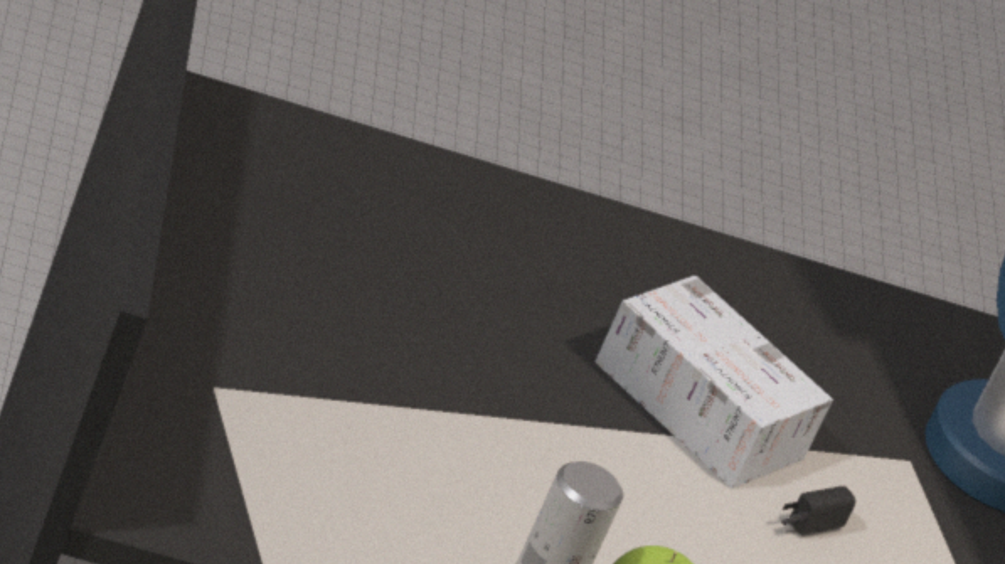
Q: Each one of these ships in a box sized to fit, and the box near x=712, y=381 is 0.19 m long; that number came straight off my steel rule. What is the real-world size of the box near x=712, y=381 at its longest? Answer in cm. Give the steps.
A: Real size ≈ 19.0 cm (from the question)
There's nothing to calculate: the length is 19.0 cm.
